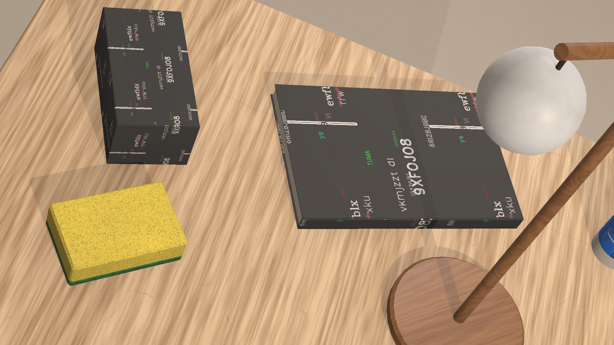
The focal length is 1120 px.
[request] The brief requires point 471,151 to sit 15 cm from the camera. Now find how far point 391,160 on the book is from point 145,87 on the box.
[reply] 25.6 cm
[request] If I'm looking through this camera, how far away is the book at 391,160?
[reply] 111.1 cm
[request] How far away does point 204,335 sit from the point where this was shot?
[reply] 96 cm
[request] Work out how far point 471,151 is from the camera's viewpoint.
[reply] 114.9 cm
